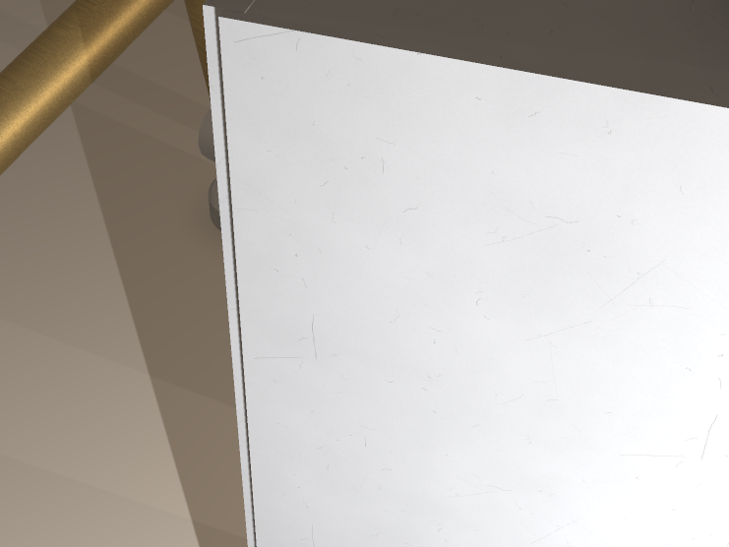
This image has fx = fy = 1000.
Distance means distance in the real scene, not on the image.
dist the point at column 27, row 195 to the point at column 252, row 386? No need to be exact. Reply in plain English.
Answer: Straight line: 80 centimeters.
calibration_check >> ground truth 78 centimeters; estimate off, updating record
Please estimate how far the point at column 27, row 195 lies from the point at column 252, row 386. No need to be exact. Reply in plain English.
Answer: No need to estimate: it's 78 centimeters.
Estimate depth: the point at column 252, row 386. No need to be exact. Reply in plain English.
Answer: 36 centimeters from the camera.
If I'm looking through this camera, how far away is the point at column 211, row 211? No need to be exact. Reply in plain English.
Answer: 102 centimeters.
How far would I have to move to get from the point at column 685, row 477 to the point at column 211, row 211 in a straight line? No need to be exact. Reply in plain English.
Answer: I get 76 centimeters.
